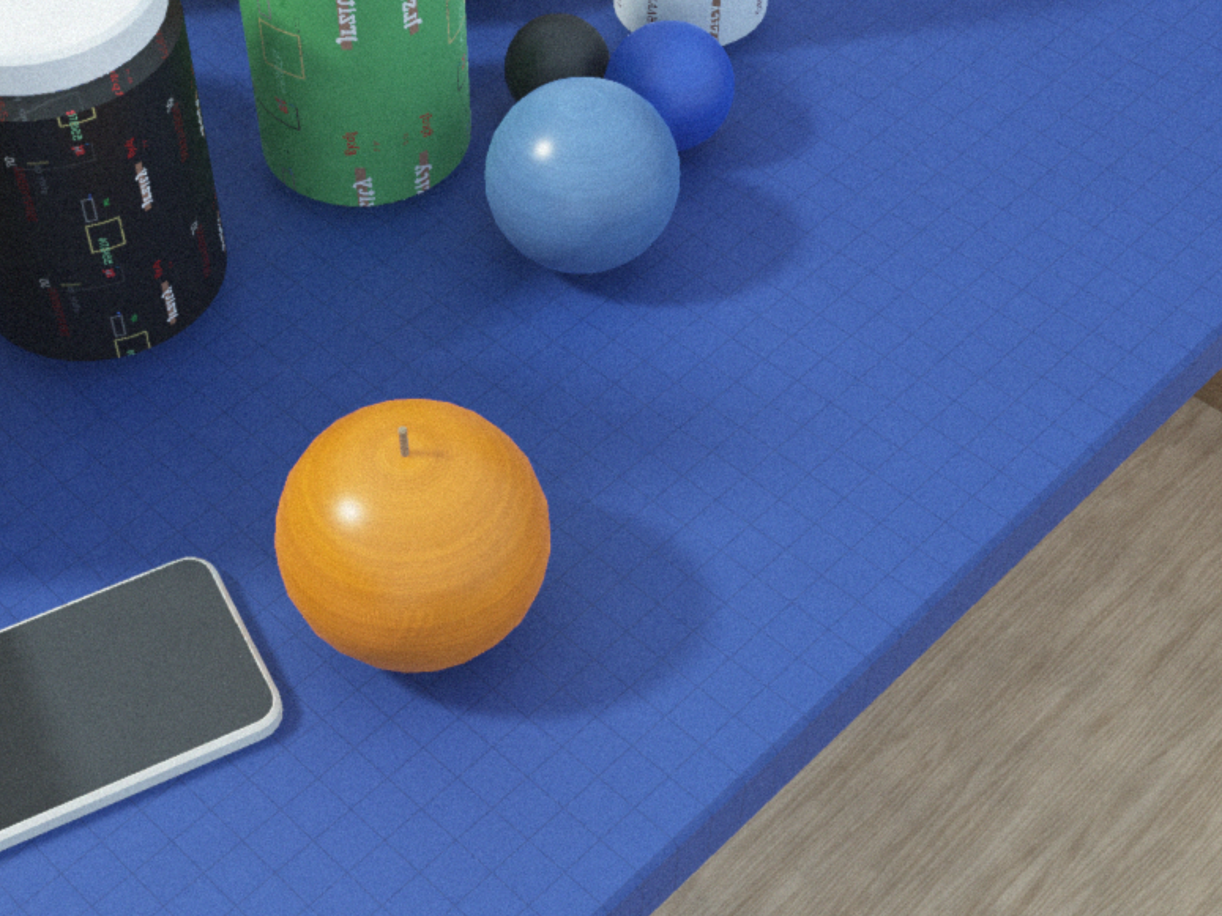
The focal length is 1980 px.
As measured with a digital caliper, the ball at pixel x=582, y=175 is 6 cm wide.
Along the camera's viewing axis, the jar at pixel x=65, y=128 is 56 cm out.
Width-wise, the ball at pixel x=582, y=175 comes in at 6 cm.
